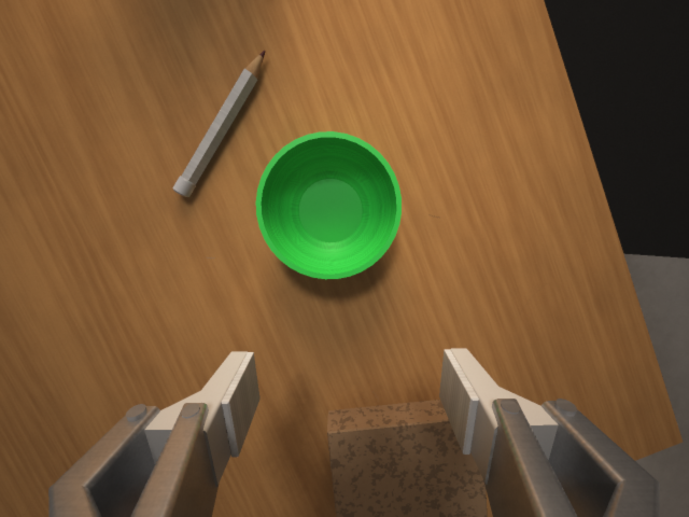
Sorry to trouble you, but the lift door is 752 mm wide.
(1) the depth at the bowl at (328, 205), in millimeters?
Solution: Somewhere near 185 mm.
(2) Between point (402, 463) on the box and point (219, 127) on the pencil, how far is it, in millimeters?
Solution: I'd say 244 mm.
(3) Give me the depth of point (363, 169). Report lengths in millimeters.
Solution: I'd say 172 mm.
